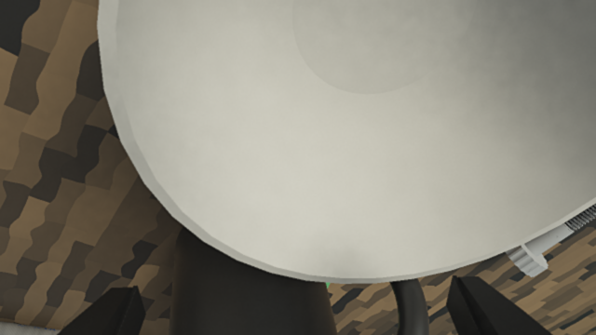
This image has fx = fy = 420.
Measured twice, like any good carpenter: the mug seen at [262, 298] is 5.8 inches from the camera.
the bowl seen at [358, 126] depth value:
6.2 inches
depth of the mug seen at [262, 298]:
5.8 inches
